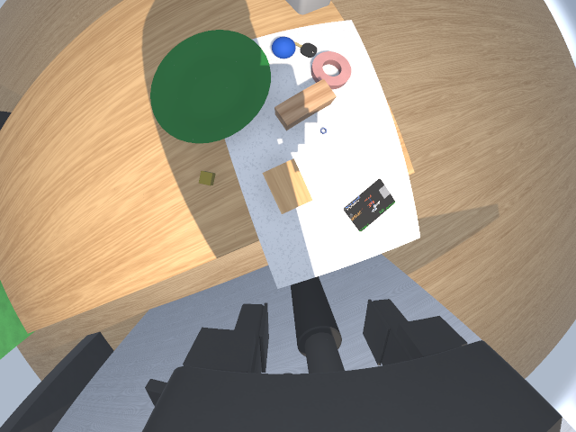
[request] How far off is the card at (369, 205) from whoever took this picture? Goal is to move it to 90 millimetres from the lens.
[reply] The card at (369, 205) sits 398 millimetres from the camera.
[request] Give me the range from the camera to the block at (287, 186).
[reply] Seen from the camera, the block at (287, 186) lies at a depth of 315 millimetres.
